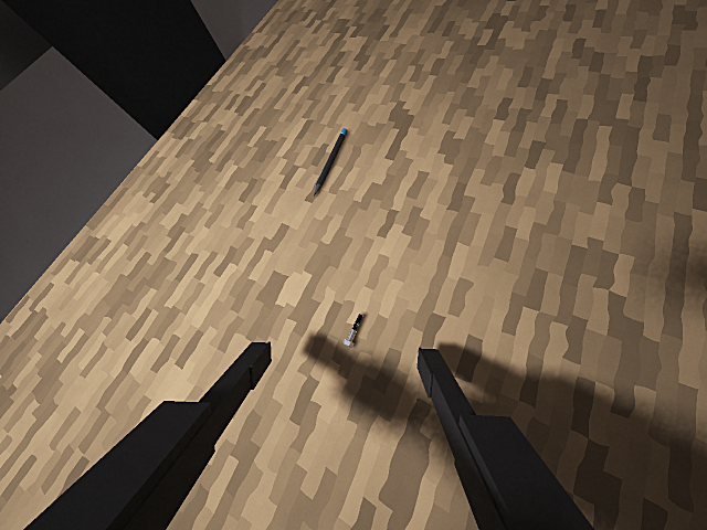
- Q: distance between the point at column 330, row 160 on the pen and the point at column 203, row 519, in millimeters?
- 326 mm
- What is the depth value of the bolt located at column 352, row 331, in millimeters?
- 198 mm
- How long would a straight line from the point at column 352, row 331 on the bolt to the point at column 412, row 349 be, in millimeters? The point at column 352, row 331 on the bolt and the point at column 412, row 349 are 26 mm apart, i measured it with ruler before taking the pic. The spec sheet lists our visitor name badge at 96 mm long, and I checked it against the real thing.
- 26 mm
